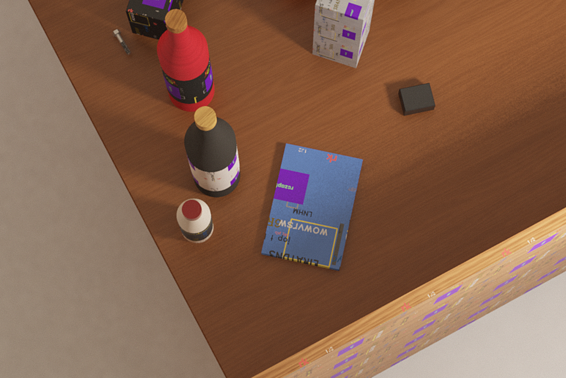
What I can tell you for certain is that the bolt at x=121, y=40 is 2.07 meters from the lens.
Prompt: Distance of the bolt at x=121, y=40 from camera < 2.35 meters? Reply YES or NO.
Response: YES

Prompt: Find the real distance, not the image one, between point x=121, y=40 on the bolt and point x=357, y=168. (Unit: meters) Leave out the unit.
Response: 0.44

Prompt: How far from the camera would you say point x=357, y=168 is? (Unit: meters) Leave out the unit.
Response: 2.01

